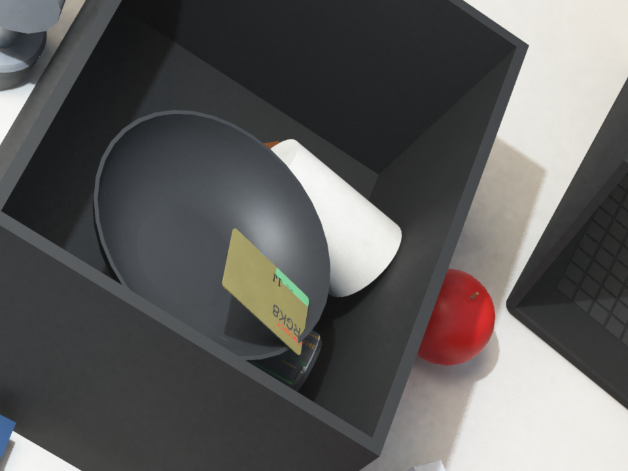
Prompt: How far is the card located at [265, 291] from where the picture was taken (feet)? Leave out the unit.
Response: 4.3

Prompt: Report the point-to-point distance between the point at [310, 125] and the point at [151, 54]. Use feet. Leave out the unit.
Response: 0.5

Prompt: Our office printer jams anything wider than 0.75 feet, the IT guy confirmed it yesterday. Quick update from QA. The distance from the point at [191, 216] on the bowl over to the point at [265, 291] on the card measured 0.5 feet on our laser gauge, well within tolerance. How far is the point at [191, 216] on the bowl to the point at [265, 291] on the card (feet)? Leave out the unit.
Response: 0.5

